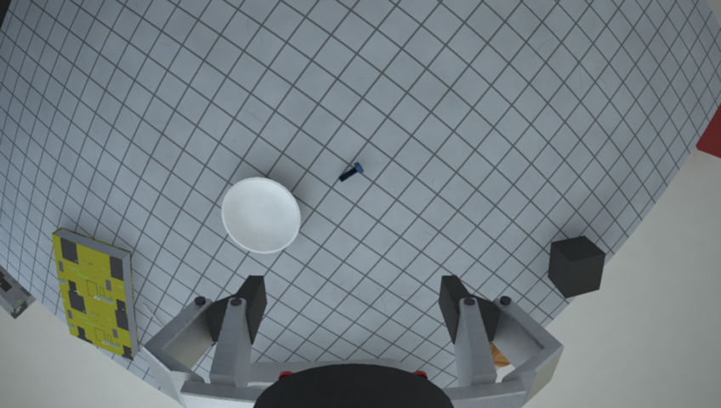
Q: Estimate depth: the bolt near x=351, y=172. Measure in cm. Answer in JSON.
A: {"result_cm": 41.9}
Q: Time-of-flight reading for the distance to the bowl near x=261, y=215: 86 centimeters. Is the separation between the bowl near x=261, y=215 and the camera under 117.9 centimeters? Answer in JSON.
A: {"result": true}
